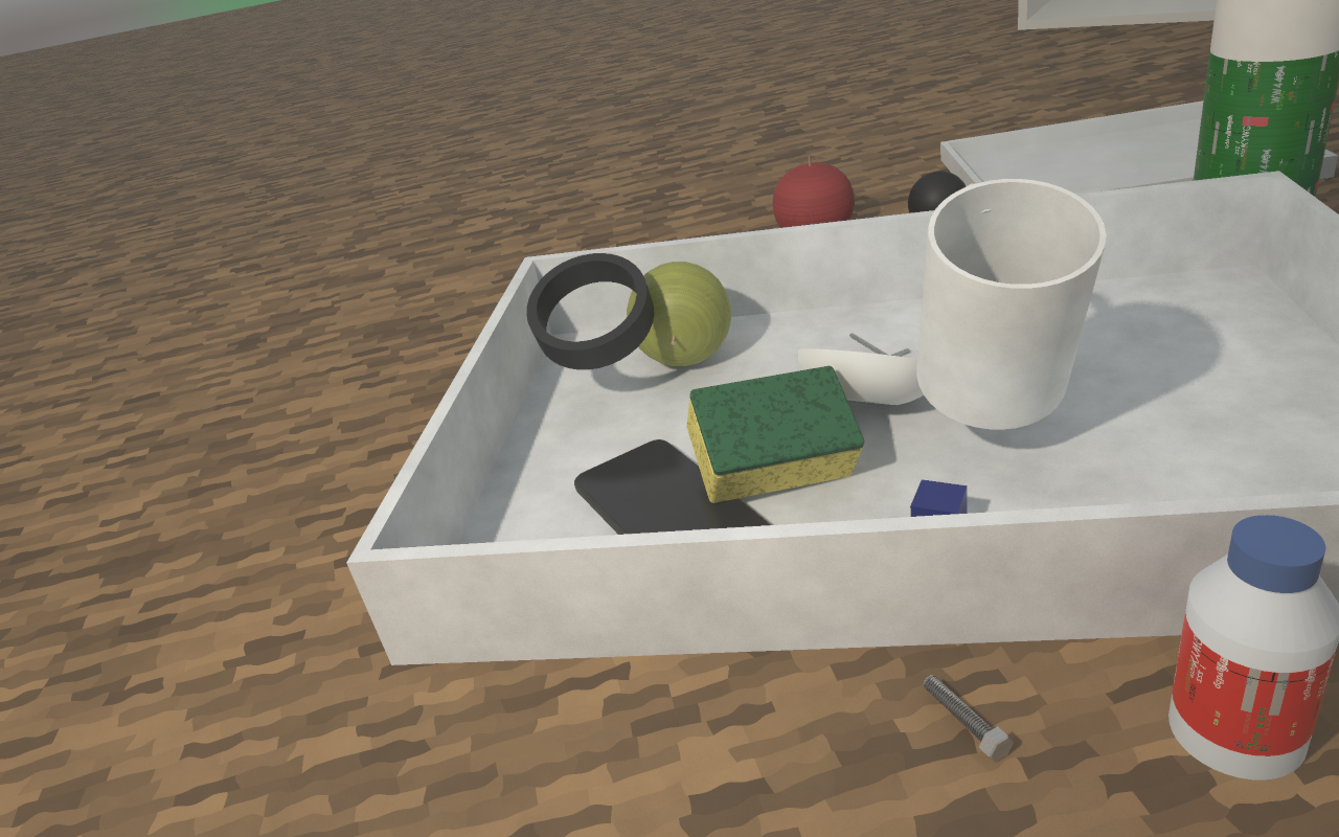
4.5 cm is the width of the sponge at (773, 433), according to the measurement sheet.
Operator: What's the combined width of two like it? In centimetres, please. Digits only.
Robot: 9
